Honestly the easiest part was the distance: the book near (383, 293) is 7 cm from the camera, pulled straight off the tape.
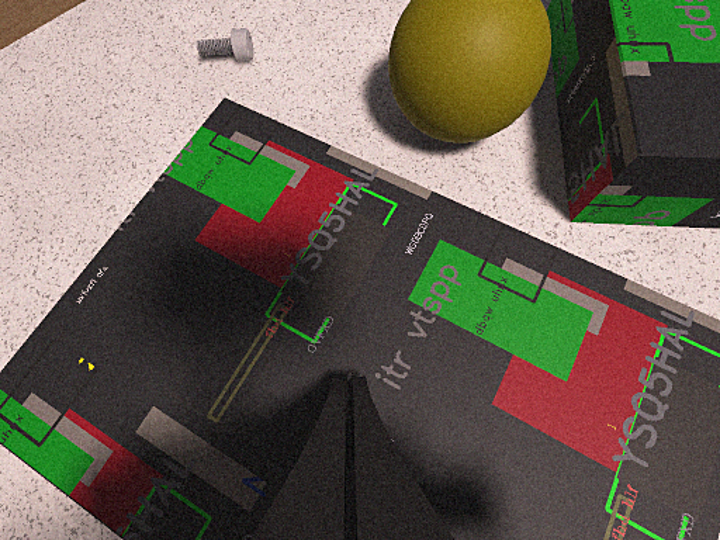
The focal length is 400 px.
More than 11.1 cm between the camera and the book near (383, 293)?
No

